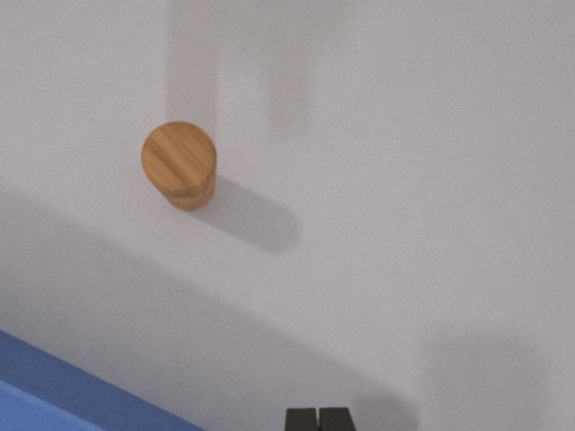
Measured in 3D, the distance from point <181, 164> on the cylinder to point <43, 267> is 9.7 centimetres.
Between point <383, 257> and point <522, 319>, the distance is 7.6 centimetres.
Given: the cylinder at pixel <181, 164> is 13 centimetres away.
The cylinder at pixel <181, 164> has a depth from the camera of 13 centimetres.
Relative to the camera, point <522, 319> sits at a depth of 22.2 centimetres.
